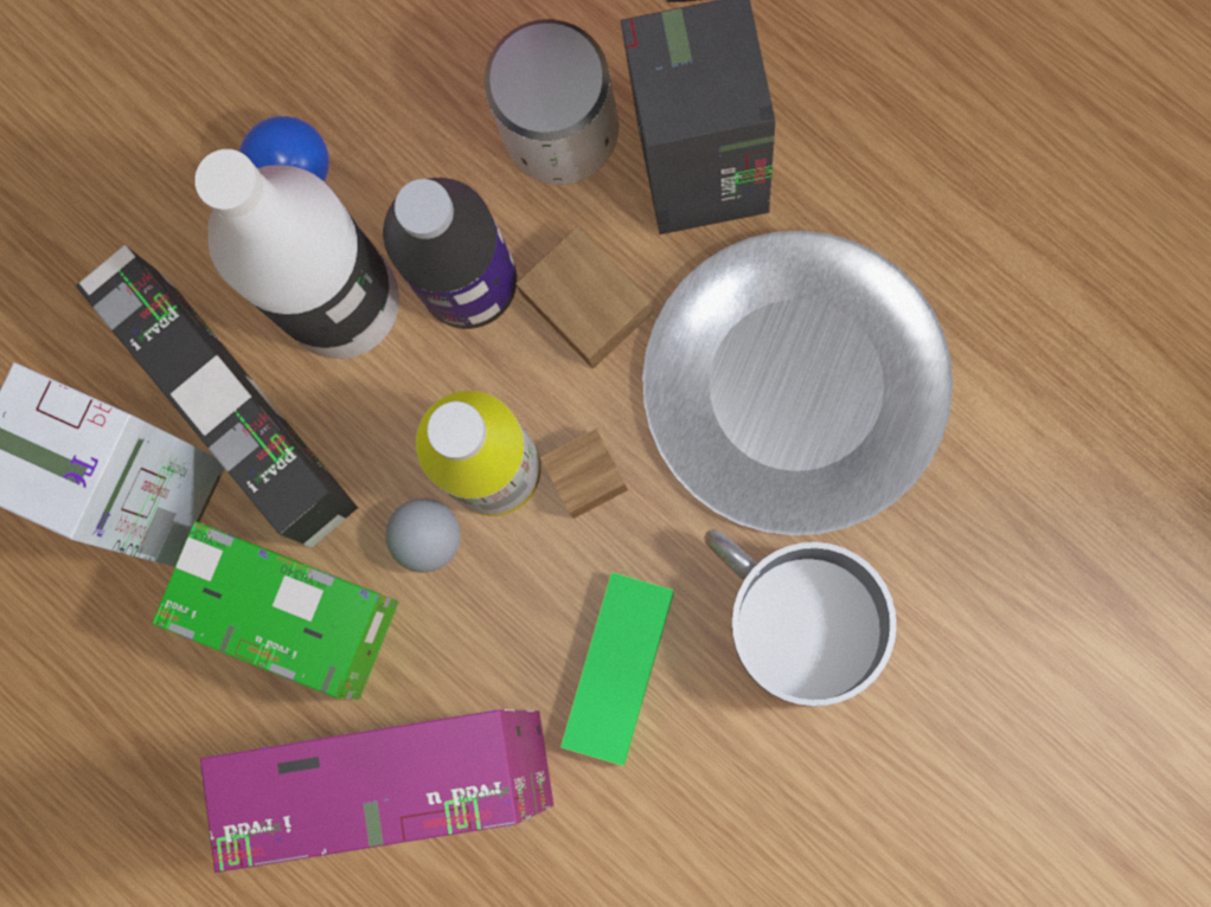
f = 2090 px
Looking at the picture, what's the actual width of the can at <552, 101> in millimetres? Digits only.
71
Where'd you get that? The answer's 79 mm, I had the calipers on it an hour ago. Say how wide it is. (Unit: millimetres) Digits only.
79
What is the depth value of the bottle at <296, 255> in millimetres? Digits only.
1227
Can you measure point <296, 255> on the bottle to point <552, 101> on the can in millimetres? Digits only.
221
